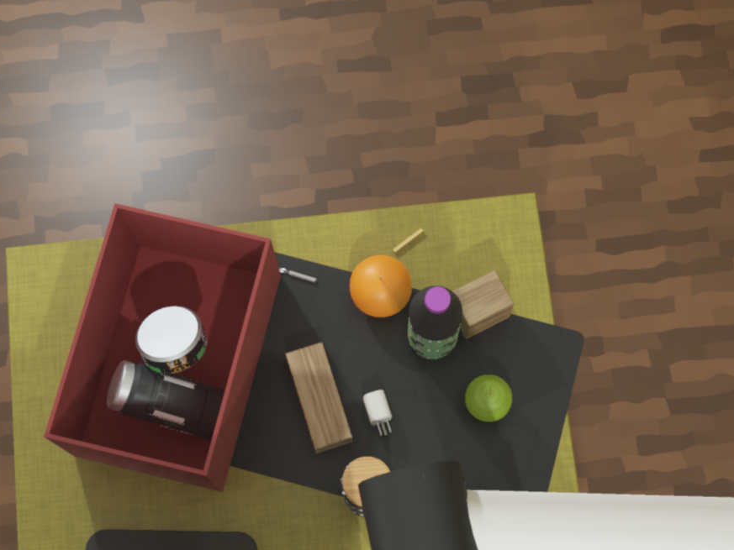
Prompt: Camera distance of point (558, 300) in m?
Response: 2.63m

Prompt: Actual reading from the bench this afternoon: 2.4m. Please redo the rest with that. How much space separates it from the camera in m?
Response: 2.4m

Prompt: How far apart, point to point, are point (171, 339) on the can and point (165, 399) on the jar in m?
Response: 0.07m

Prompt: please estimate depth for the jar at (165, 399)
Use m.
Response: 1.59m

